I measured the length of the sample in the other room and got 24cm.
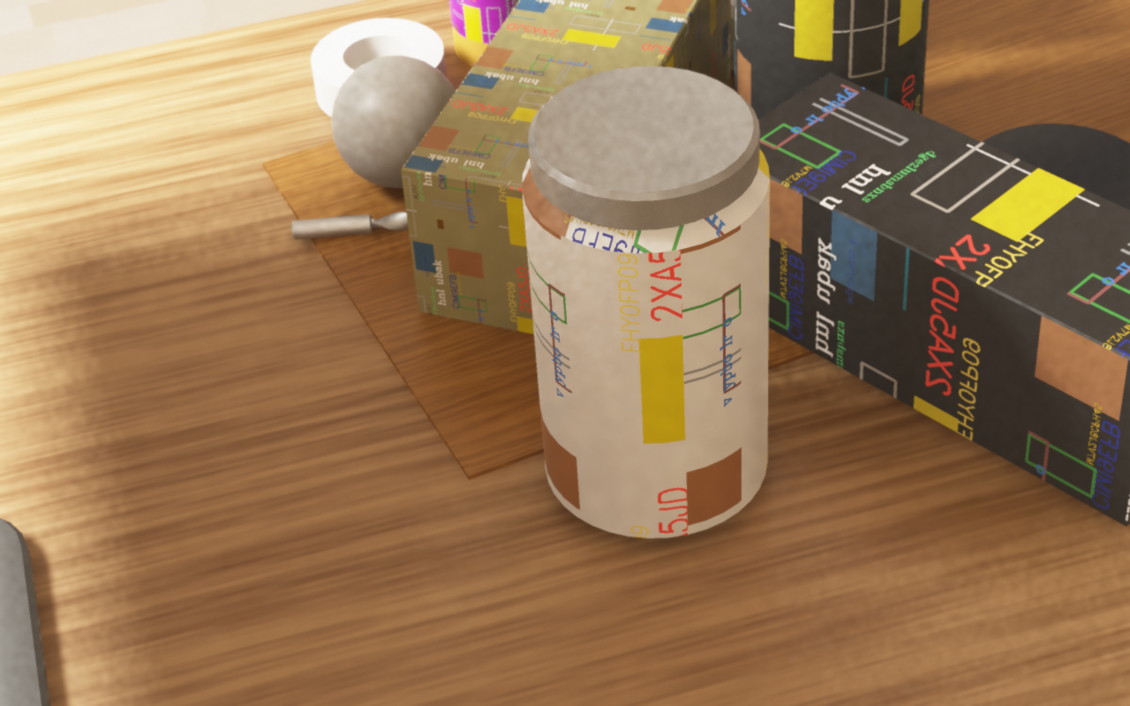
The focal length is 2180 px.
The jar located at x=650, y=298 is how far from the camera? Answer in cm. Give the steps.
Actual size ≈ 16.6 cm
Edge pixels: (645, 66), (645, 537)
Size in the image = 537 − 66 = 471 px
Depth = focal length × actual size ÷ size in the image = 2180 × 16.6 ÷ 471 = 76.8 cm
